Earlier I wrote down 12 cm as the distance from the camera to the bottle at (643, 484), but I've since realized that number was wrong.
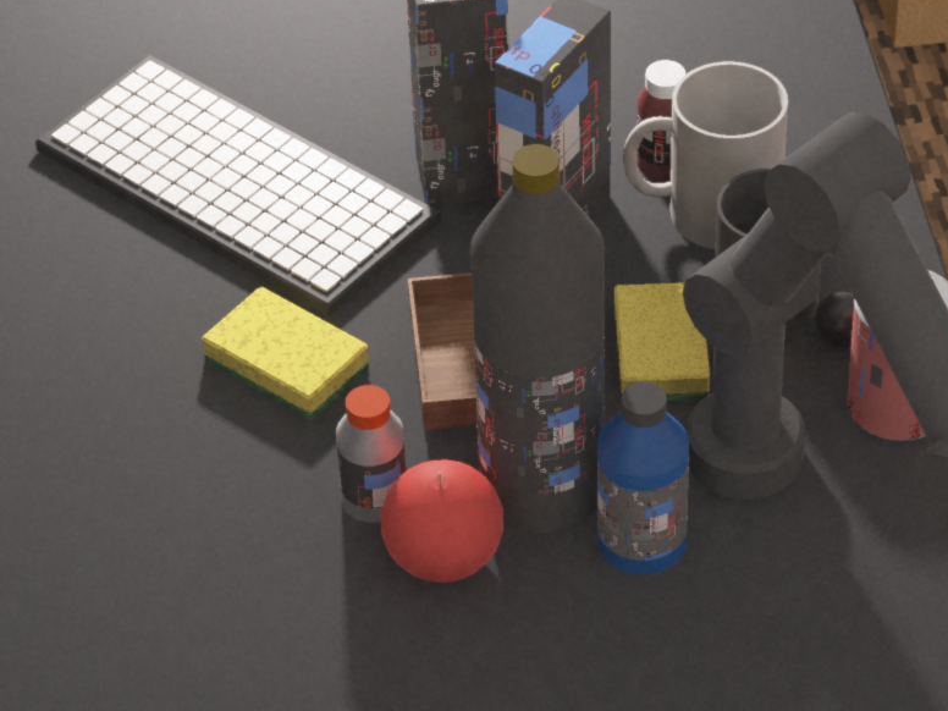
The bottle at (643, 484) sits 221 cm from the camera.
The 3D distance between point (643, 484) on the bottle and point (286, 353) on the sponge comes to 32 cm.
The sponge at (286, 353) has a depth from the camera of 239 cm.
